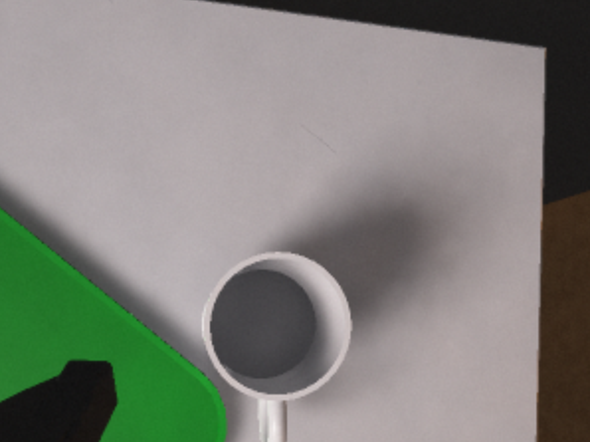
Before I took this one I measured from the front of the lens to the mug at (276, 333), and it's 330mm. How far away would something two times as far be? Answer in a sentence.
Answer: That would be 660mm.
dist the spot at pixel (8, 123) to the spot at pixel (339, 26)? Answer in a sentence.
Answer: The segment joining the spot at pixel (8, 123) and the spot at pixel (339, 26) has a length of 171mm.
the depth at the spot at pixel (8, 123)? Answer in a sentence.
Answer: Relative to the camera, the spot at pixel (8, 123) sits at a depth of 329mm.
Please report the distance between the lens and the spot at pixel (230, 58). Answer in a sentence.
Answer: Measured from the camera, the spot at pixel (230, 58) is 349mm away.
